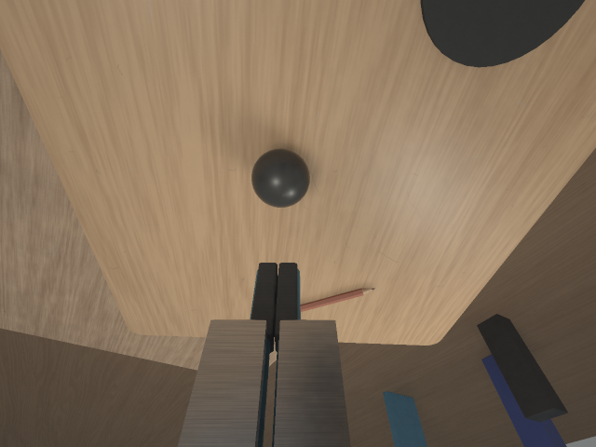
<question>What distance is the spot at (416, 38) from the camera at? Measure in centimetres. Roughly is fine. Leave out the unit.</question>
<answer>19</answer>
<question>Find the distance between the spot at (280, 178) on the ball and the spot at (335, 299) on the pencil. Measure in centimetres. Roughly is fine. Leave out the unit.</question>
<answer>19</answer>
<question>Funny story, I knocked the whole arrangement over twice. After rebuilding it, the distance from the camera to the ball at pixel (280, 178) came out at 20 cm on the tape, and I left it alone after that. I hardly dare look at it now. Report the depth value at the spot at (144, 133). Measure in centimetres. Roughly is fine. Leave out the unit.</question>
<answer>22</answer>
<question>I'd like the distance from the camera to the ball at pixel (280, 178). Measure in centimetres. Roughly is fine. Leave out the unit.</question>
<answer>20</answer>
